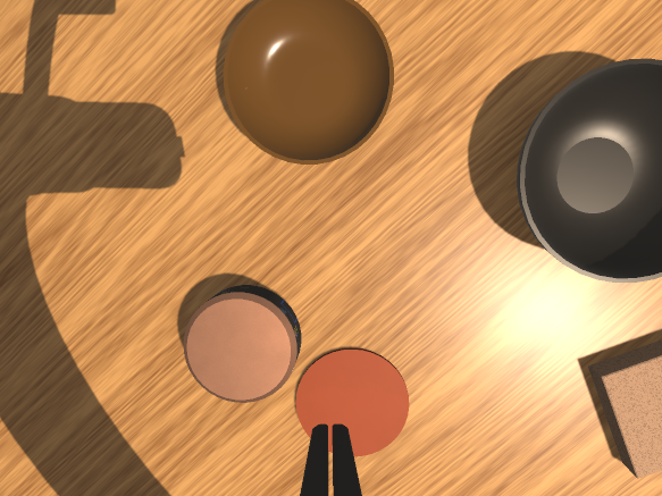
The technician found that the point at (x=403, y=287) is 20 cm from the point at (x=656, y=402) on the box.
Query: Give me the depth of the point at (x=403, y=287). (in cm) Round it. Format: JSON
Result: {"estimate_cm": 37}
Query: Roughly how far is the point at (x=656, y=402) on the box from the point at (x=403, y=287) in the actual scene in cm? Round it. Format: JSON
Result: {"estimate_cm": 20}
